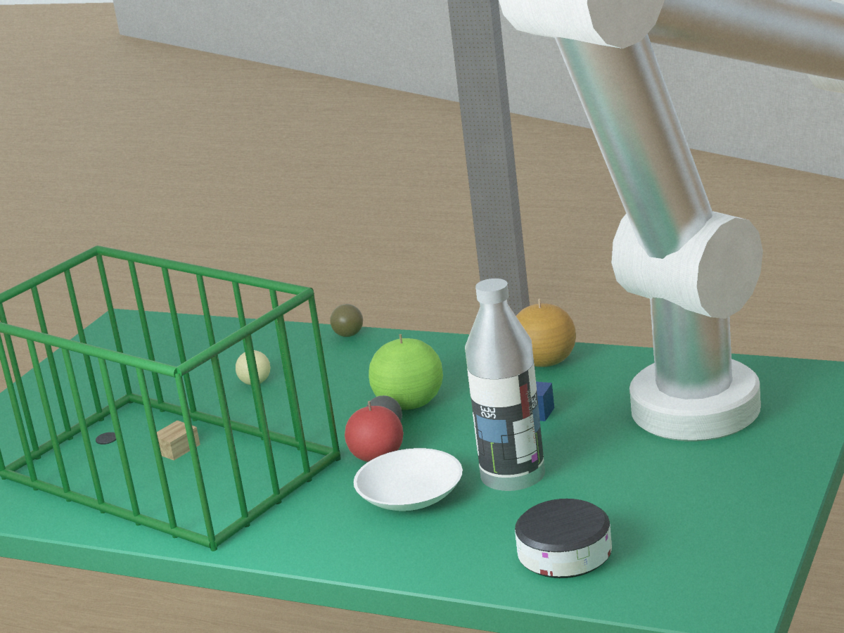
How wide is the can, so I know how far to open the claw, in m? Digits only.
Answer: 0.08
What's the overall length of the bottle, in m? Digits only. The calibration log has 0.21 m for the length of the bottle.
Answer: 0.21
